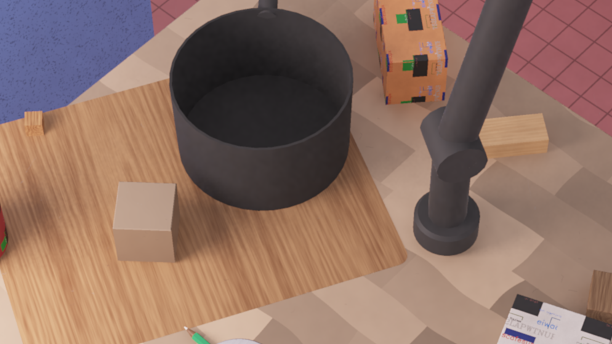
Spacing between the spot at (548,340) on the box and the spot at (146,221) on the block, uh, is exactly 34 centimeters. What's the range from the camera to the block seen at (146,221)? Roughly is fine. 150 centimeters.
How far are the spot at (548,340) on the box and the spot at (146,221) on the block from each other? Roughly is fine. 34 centimeters.
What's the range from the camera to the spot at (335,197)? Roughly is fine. 158 centimeters.
